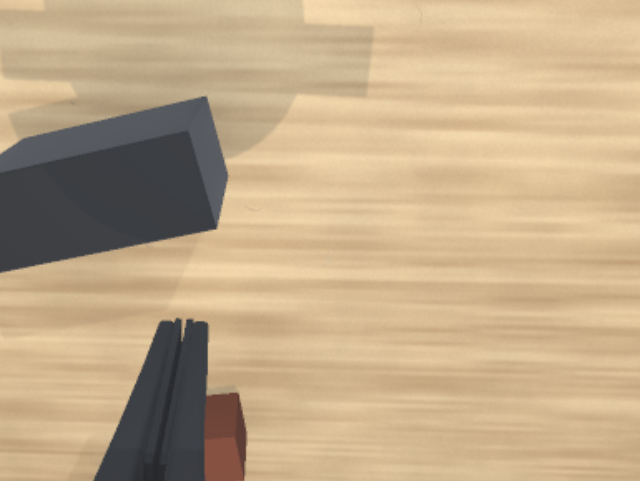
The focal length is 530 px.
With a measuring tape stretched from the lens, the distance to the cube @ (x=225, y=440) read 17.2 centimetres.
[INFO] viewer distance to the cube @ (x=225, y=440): 17.2 centimetres
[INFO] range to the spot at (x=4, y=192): 11.1 centimetres
